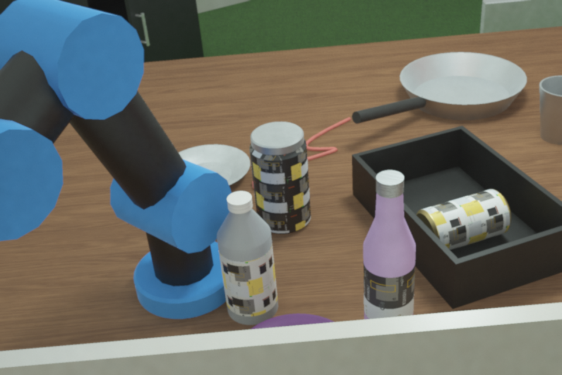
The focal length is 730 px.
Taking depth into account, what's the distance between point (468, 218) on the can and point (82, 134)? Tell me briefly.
530 millimetres or so.
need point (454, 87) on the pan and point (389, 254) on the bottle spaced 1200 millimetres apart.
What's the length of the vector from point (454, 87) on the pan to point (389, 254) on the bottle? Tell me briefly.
748 millimetres or so.
